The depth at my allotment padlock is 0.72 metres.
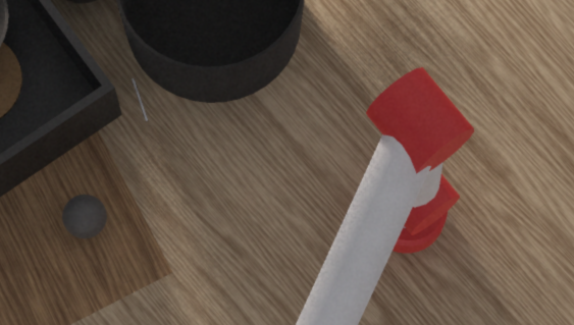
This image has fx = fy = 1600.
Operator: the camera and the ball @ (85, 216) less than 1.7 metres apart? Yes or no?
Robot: yes
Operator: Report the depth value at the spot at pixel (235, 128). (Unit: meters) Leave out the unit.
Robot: 1.47
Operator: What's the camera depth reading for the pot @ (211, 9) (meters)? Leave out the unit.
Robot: 1.5
